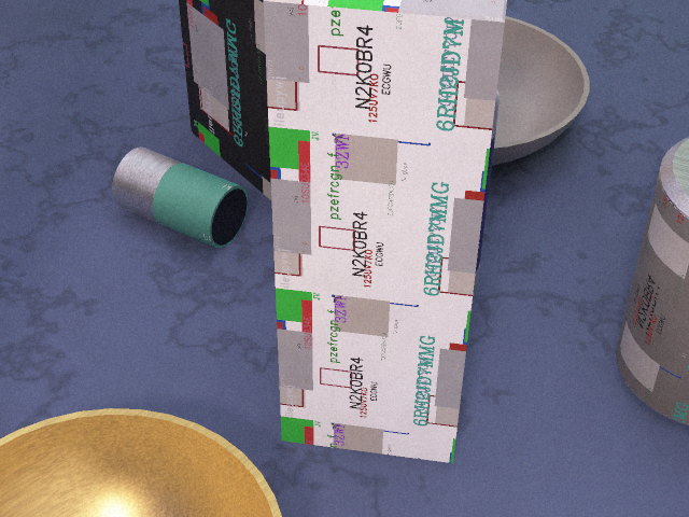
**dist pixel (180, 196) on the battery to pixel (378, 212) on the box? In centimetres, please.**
That's roughly 19.1 centimetres.

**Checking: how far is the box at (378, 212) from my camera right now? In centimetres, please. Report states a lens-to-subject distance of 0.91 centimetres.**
That 0.91 centimetres doesn't fit this picture. I'd estimate 38.6 centimetres.

